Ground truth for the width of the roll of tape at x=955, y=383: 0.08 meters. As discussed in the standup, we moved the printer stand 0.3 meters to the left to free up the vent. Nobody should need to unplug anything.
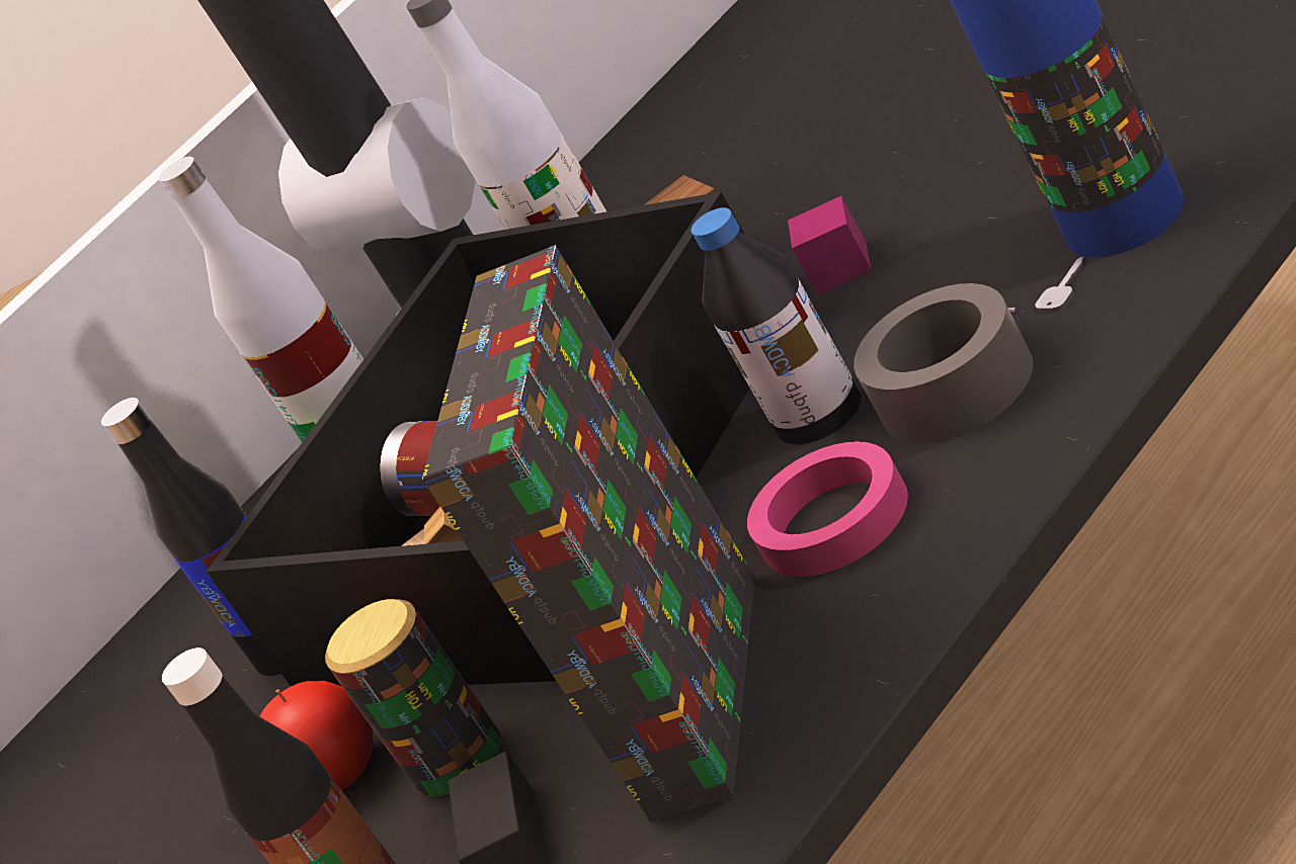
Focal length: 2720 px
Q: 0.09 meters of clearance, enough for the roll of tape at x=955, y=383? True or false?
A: True.
